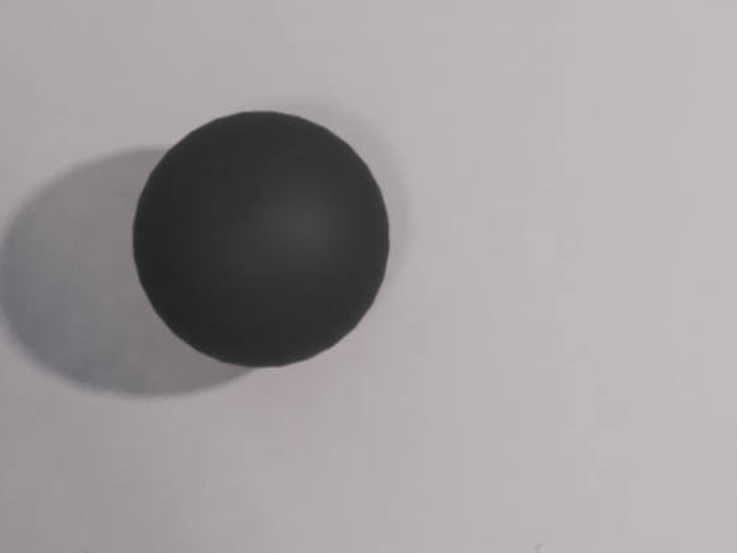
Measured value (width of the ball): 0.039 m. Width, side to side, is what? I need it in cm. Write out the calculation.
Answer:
Actual span ≈ 3.9 cm (as stated)
Answer: 3.9 cm
